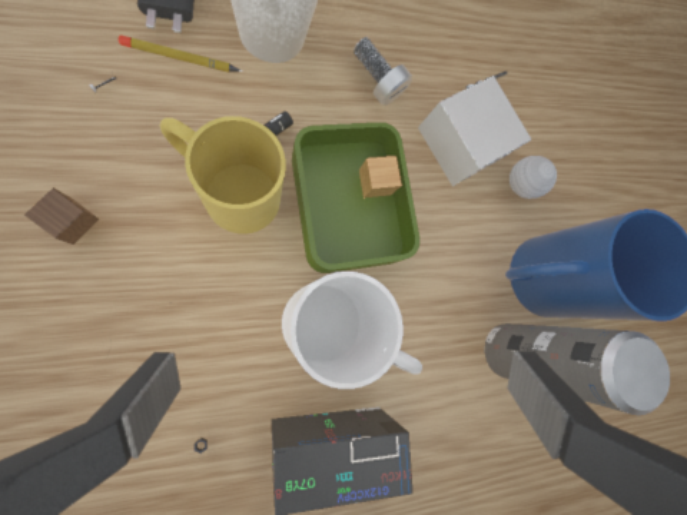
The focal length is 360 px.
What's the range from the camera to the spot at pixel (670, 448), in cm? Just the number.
38.9
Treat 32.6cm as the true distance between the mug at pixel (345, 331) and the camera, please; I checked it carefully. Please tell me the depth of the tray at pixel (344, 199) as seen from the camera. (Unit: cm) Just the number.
34.4
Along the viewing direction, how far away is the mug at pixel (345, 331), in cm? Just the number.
32.6
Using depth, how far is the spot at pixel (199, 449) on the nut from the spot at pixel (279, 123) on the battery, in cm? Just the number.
28.5
